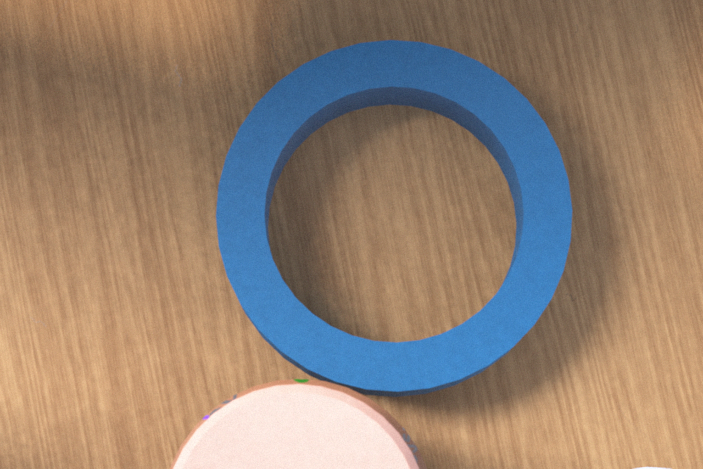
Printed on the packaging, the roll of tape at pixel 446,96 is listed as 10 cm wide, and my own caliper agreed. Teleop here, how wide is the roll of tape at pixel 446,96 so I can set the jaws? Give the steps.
Real size = 10.0 cm, as given
There's nothing to calculate: the width is 10.0 cm.
